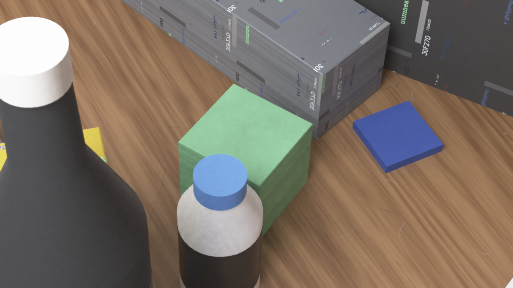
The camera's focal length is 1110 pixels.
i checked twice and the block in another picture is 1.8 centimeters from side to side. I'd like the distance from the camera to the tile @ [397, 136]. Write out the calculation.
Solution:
Physical size ≈ 4.7 cm
Edge pixels: (367, 148), (427, 124)
Apparent size = √((427 - 367)² + (148 - 124)²) = 65 px
Distance from the camera = focal length · physical size / apparent size = 1110 · 4.7 / 65 = 80.3 cm
